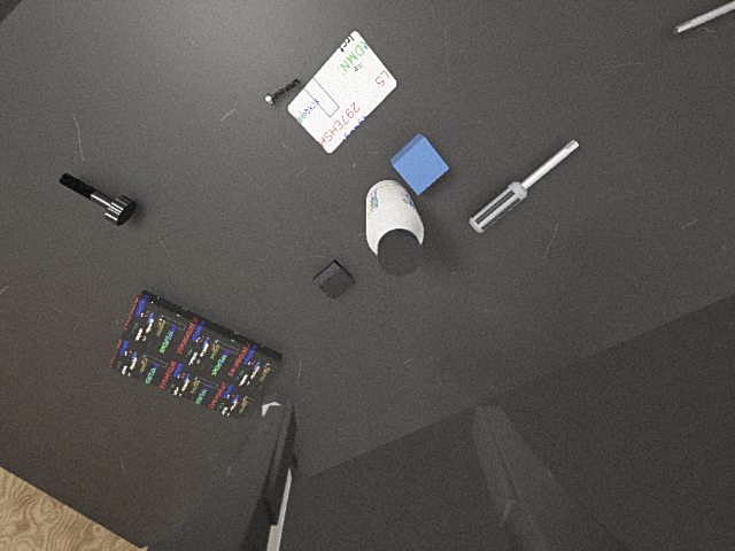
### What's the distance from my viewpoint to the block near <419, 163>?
approximately 0.305 m

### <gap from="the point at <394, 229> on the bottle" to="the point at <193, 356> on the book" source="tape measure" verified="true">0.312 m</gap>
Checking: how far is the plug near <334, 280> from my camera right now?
approximately 0.371 m

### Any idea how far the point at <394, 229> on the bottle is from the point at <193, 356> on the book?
0.312 m

